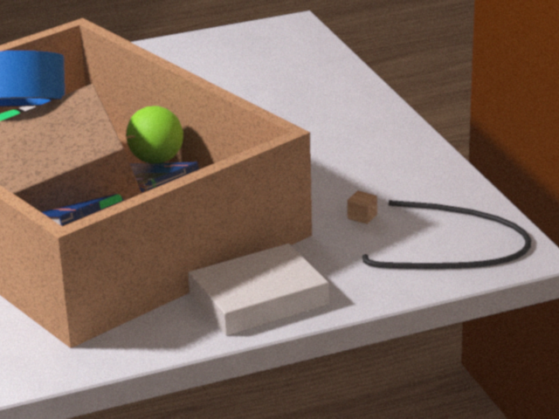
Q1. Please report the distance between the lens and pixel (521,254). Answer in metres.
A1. 1.59 m

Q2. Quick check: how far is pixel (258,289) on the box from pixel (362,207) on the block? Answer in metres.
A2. 0.19 m

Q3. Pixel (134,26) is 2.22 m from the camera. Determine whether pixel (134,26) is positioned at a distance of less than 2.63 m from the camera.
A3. yes

